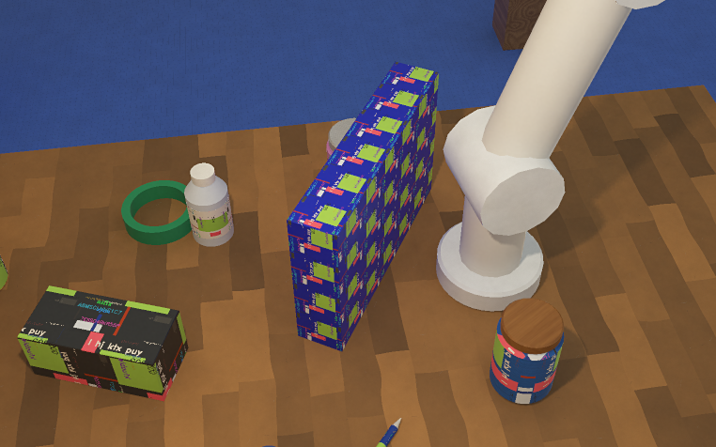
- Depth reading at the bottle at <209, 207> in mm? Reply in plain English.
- That's 1109 mm.
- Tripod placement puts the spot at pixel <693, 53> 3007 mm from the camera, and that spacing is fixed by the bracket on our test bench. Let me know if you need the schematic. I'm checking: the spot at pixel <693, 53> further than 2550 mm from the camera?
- yep
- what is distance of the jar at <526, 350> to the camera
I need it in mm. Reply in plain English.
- The depth is 921 mm.
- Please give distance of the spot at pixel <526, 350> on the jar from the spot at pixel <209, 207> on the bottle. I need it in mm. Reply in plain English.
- I get 436 mm.
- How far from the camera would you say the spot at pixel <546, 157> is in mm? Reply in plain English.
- The camera is 951 mm from the spot at pixel <546, 157>.
